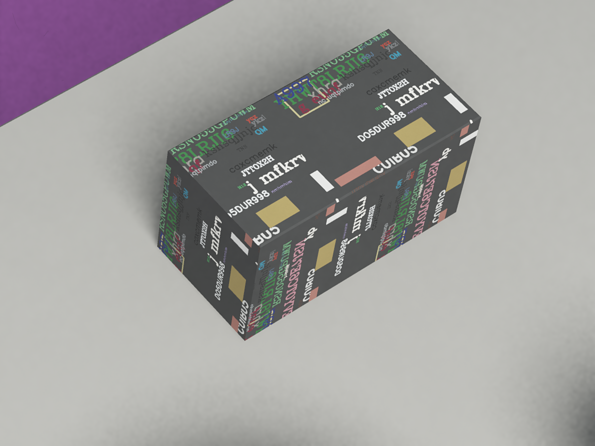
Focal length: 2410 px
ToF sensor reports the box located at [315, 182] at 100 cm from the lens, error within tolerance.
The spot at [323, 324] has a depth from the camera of 104 cm.
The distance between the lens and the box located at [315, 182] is 100 cm.
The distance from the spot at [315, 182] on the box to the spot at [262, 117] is 4 cm.
